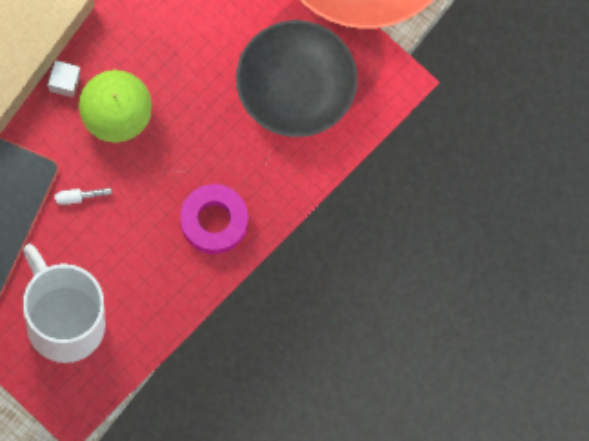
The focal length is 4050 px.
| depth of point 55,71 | 3.9 m |
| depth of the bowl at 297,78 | 3.93 m |
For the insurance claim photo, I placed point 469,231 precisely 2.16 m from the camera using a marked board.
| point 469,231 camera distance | 2.16 m |
